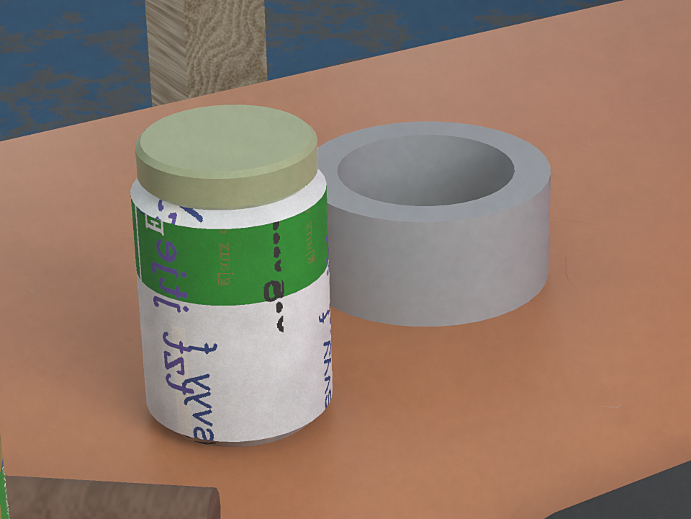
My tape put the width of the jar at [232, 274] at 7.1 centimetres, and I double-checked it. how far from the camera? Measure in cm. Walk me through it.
Real span ≈ 7.1 cm (your figure)
Edge pixels: (137, 278), (328, 272)
Span in pixels = √((328 - 137)² + (278 - 272)²) = 191 px
Focal length ≈ 2040 px
Distance from the camera = focal length · real span / span in pixels = 2040 · 7.1 / 191 = 75.8 cm
